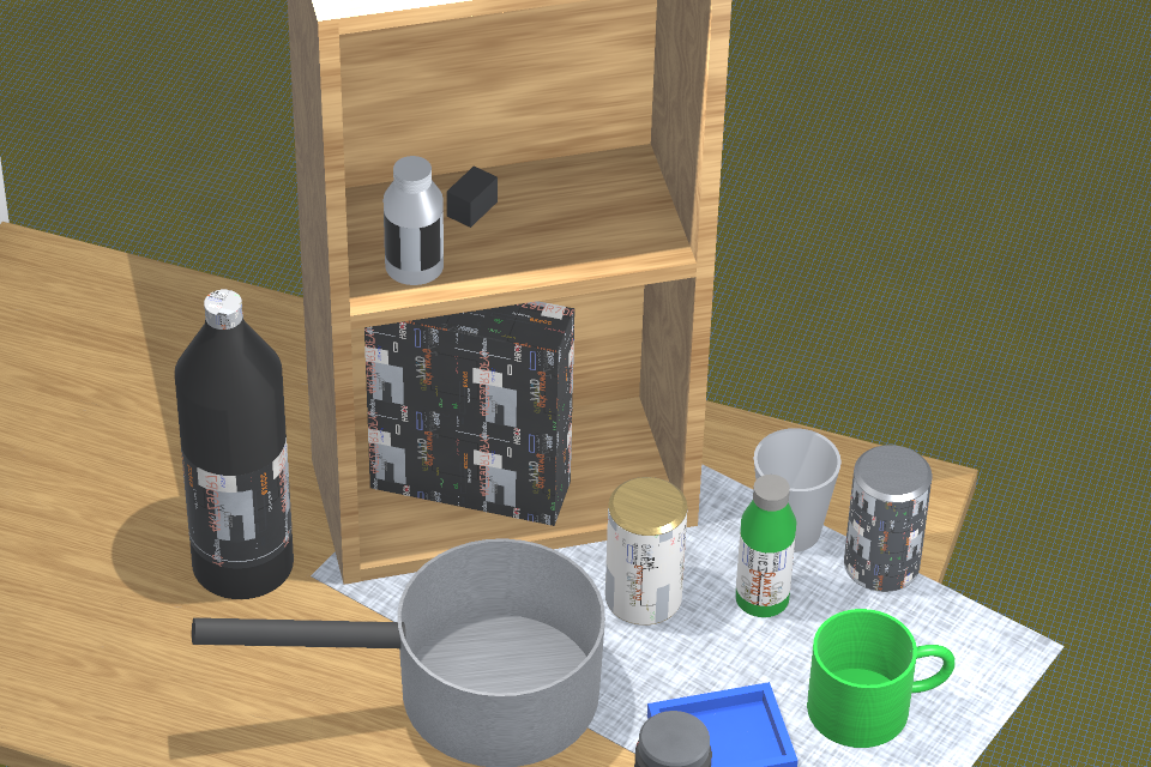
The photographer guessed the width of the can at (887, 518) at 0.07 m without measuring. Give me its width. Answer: Something like 0.06 m.
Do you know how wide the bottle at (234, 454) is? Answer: Around 0.09 m across.
